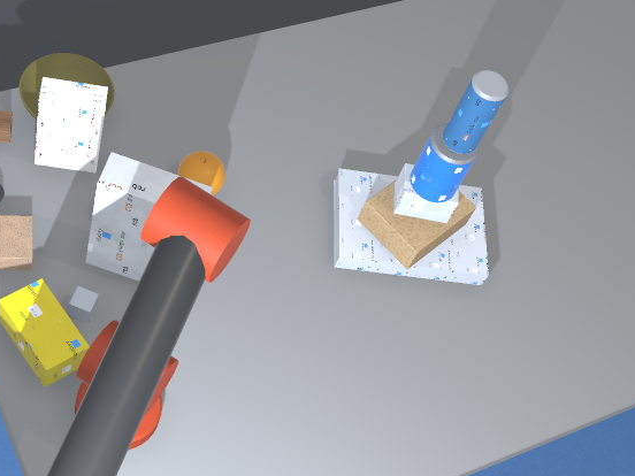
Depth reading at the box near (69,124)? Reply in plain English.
In camera coordinates, the box near (69,124) has a depth of 6 feet.
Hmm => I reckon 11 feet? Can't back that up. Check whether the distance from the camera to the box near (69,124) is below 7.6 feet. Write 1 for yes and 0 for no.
1
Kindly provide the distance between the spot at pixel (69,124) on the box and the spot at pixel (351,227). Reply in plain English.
The direct distance between the spot at pixel (69,124) on the box and the spot at pixel (351,227) works out to 1.5 feet.
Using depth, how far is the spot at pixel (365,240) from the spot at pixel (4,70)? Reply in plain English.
The segment joining the spot at pixel (365,240) and the spot at pixel (4,70) has a length of 2.7 feet.
